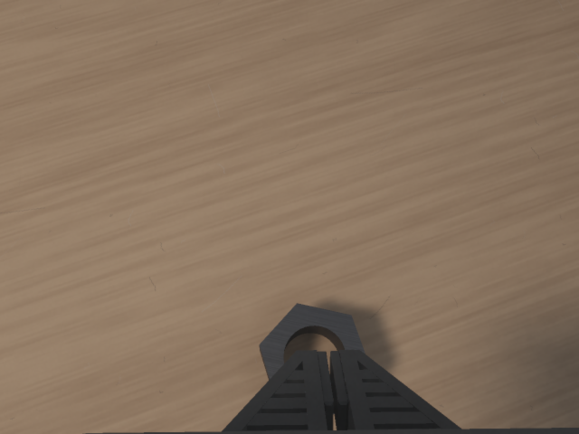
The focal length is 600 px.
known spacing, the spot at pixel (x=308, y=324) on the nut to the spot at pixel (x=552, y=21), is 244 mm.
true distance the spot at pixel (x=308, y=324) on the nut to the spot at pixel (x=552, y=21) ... 244 mm
